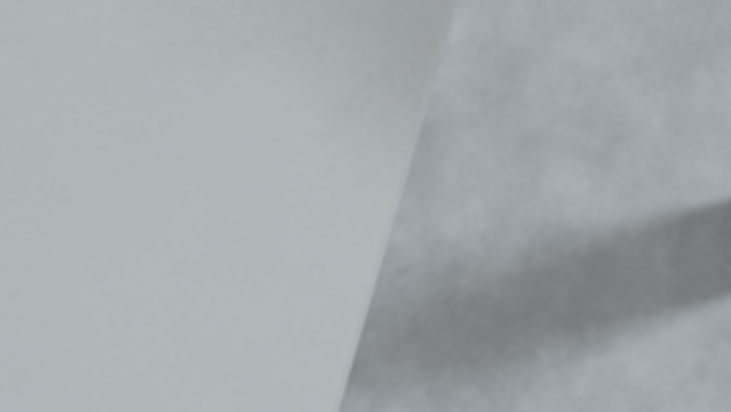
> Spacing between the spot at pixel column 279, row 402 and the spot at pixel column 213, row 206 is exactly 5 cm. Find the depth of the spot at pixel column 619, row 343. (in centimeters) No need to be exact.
87
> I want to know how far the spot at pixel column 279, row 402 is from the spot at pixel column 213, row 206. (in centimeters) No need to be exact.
5
